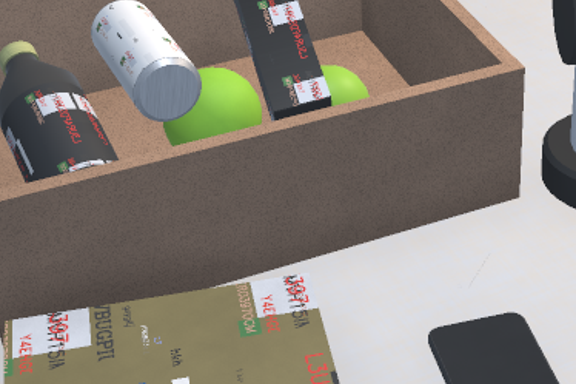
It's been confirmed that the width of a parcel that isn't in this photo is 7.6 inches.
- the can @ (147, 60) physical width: 2 inches.
